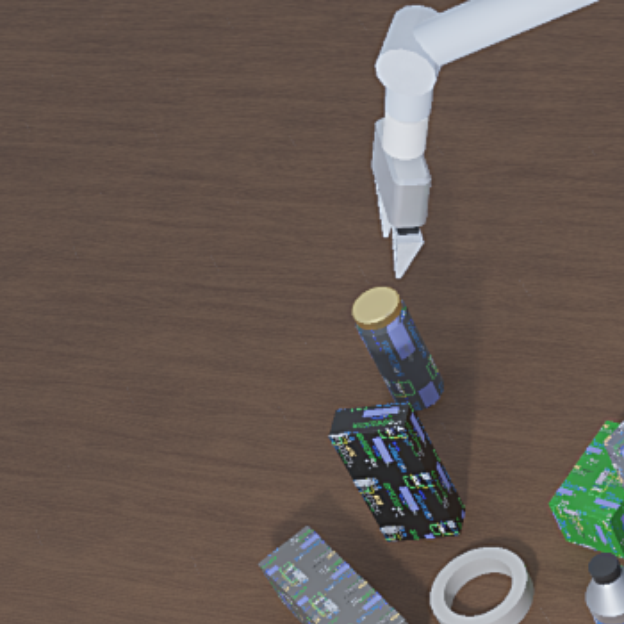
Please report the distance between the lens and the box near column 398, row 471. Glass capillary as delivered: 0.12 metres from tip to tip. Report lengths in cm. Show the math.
Real size: about 9.4 cm
Endpoints: (360, 492), (436, 453)
Size in pixels = sqrt((436 - 360)^2 + (492 - 453)^2) = 85 px
Focal length: about 2430 px
Distance = focal length * real size / size in pixels = 2430 * 9.4 / 85 = 268.7 cm
